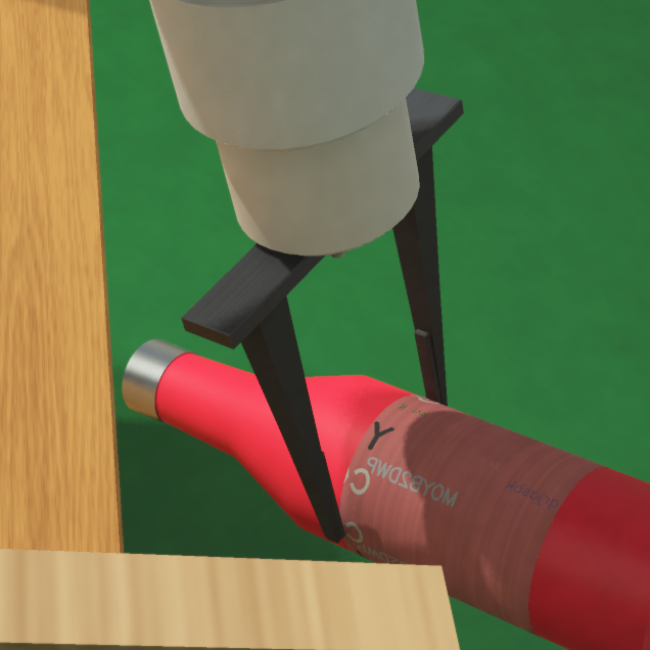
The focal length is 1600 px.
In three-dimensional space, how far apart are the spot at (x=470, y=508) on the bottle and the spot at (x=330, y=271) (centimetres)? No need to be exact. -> about 123 cm
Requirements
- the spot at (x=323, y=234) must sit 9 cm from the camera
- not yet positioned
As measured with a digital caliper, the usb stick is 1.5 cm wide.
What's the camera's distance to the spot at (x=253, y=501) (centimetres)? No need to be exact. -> about 149 cm
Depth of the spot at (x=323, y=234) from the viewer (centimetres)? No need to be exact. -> about 46 cm
